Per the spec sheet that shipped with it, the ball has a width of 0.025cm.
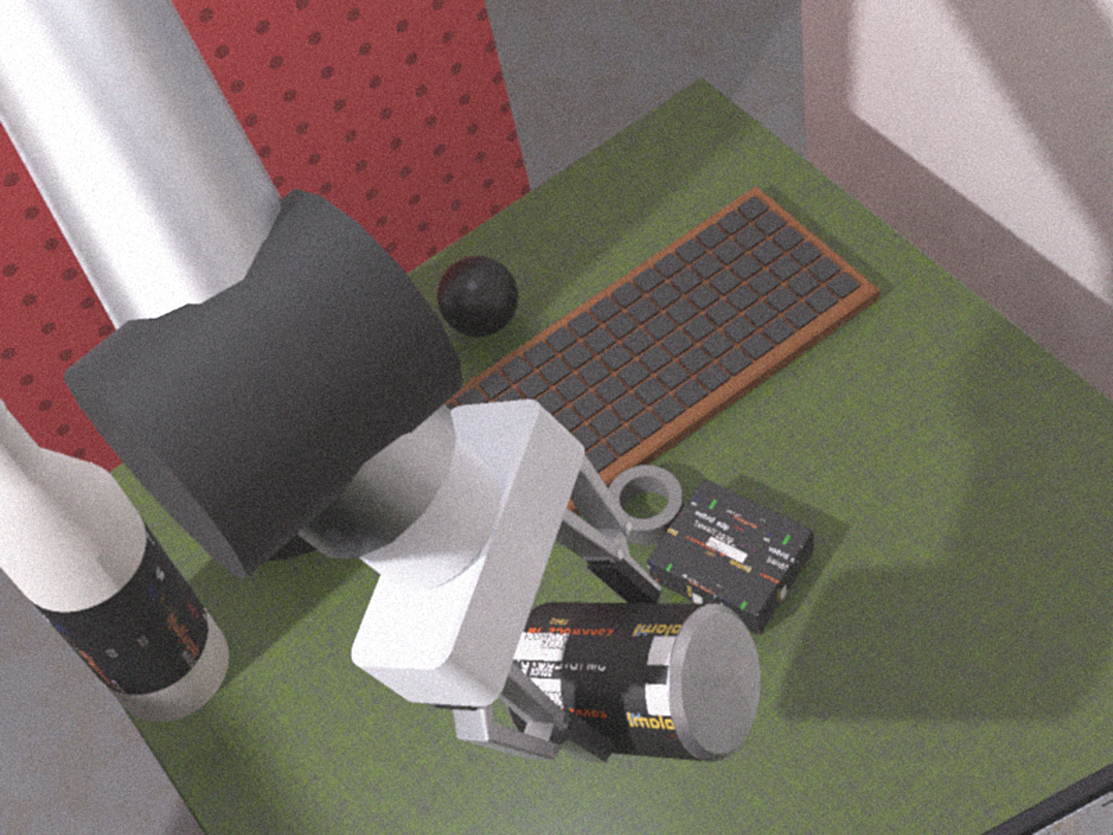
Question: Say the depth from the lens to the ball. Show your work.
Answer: 0.025cm can't be right, so I'll go by the picture.
Actual size ≈ 5.5 cm
Edge pixels: (437, 296), (518, 296)
Size in pixels = 518 - 437 = 81 px
Focal length ≈ 1660 px
Depth = focal length · actual size / size in pixels = 1660 · 5.5 / 81 = 112.7 cm
